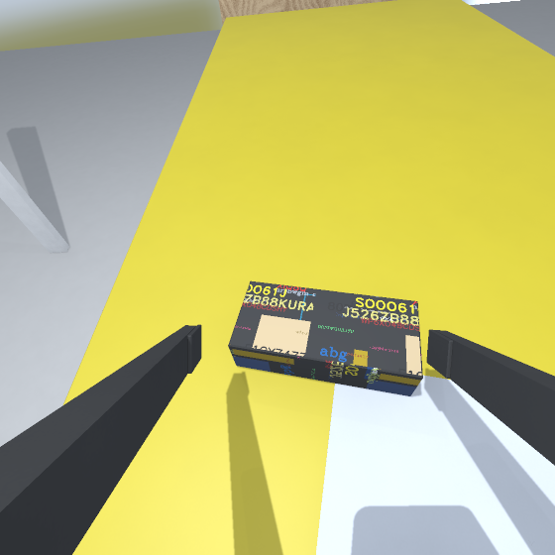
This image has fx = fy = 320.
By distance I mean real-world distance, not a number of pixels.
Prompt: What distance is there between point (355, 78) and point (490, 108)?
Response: From point (355, 78) to point (490, 108) it is 193 mm.

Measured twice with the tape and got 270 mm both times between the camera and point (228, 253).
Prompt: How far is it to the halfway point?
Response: Going by the figure you gave, it's 135 mm.

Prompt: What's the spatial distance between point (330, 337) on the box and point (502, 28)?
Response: The direct distance between point (330, 337) on the box and point (502, 28) works out to 733 mm.

